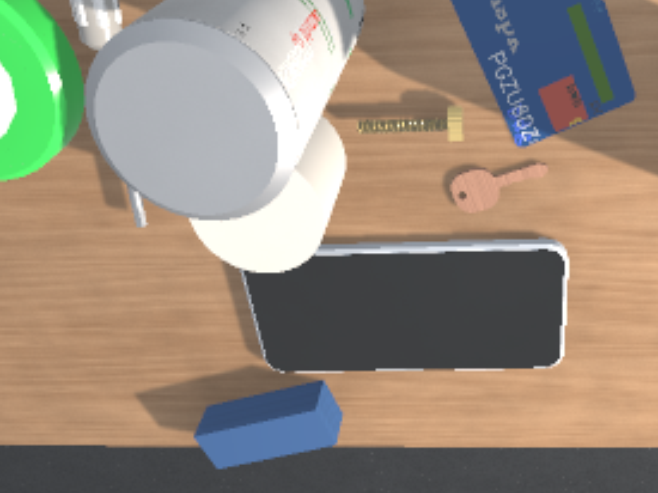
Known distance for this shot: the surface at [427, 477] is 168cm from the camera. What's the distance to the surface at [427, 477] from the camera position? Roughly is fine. Using the given value, 168cm.
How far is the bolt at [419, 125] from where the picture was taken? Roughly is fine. That's 31cm.
